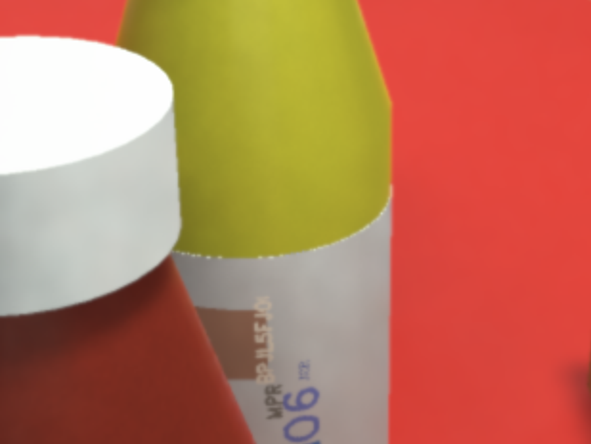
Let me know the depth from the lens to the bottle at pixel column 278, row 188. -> About 0.211 m from the camera.
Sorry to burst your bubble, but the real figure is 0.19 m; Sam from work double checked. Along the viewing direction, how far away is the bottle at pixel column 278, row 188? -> From what you told me, 0.19 m.
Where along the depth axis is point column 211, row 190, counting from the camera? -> That's 0.19 m.
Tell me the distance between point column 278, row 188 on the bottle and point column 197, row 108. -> 0.014 m
